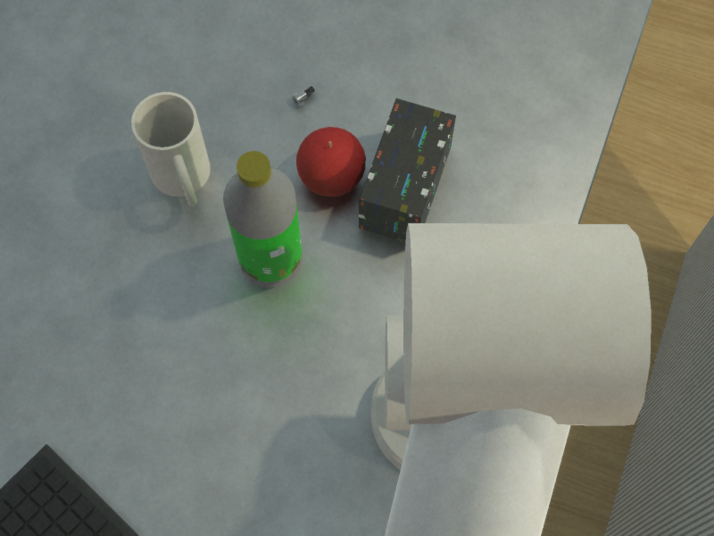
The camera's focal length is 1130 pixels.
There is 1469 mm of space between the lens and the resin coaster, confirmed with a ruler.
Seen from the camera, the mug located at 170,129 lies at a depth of 1218 mm.
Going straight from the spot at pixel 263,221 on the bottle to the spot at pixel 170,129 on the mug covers 234 mm.
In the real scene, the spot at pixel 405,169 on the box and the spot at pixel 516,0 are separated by 301 mm, point to point.
